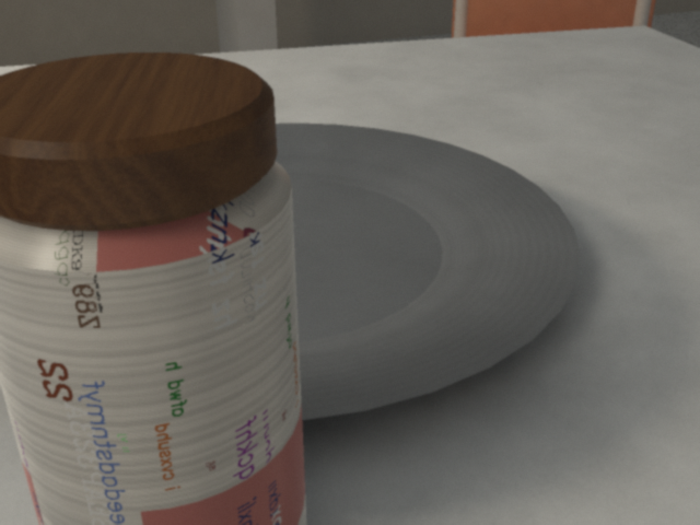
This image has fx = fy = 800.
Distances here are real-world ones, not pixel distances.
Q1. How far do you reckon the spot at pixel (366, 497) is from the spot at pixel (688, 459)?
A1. 0.094 m

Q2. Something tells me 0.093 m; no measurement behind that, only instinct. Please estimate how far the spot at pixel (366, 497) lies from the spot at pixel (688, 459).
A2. 0.094 m

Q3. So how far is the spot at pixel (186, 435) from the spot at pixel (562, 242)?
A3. 0.209 m

